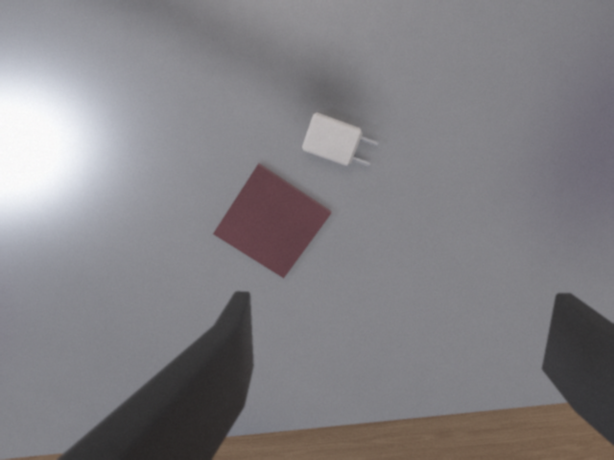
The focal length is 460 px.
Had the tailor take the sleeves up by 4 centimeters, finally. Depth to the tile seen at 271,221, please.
43.1 centimeters
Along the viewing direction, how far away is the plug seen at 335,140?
39.5 centimeters
